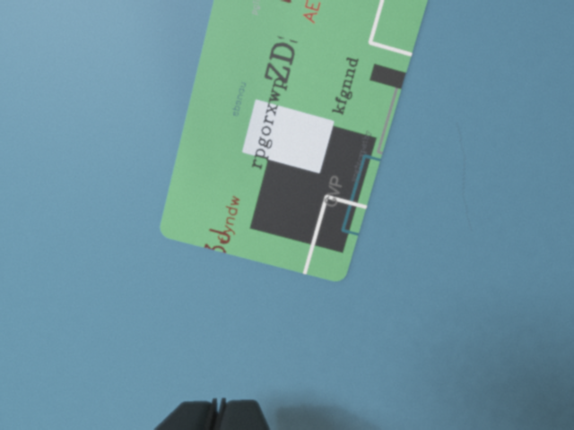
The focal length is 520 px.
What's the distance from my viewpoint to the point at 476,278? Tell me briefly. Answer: Depth: 14.9 cm.
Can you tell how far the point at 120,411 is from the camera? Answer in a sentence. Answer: I'd say 15.4 cm.
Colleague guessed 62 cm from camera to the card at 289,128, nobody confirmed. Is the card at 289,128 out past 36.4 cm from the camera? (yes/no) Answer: No
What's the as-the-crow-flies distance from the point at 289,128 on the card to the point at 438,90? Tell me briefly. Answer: Straight line: 4.2 cm.
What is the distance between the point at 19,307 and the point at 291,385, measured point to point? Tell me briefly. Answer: Somewhere around 8.1 cm.
